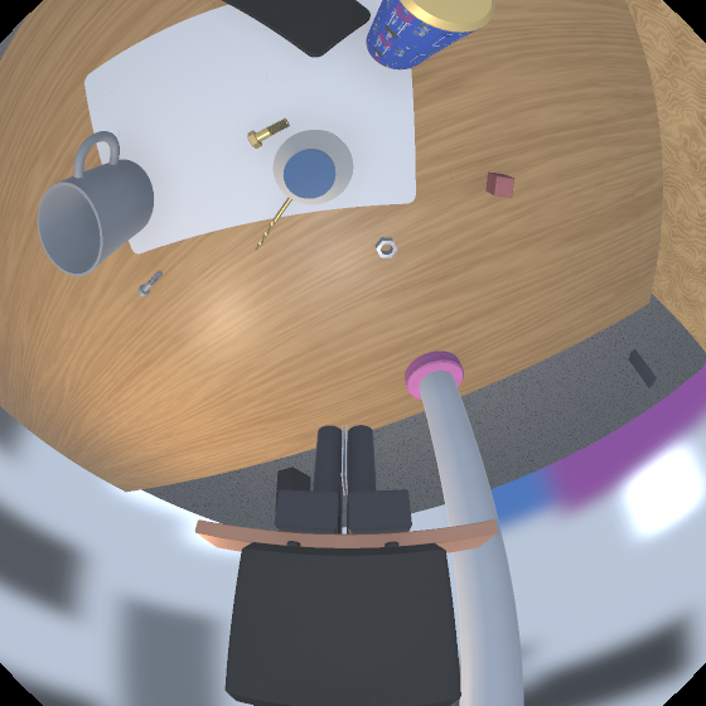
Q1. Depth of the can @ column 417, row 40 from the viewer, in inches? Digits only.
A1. 4

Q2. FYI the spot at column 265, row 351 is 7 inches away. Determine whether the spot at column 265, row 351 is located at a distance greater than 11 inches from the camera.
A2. no

